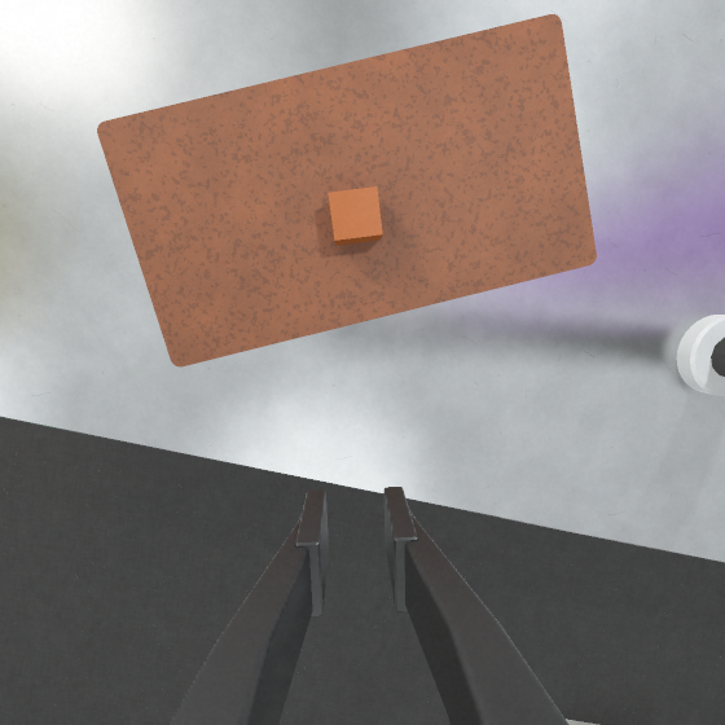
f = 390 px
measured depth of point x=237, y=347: 16.3 inches.
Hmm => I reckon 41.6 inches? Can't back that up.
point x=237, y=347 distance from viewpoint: 16.3 inches.
